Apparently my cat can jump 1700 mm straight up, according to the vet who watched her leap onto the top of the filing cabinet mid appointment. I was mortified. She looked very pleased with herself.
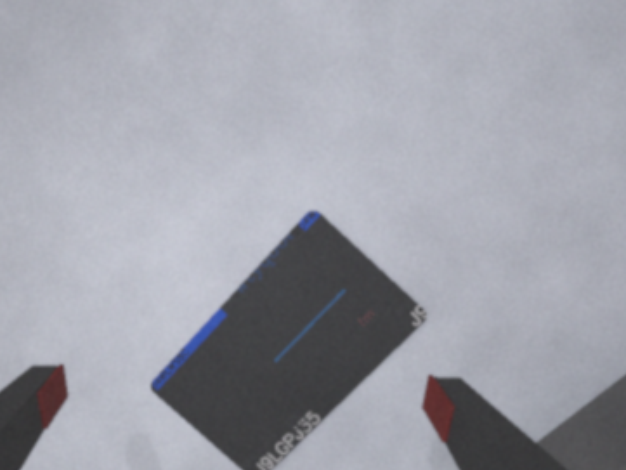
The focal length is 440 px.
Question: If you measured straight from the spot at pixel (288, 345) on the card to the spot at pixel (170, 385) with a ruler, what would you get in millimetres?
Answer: 45 mm

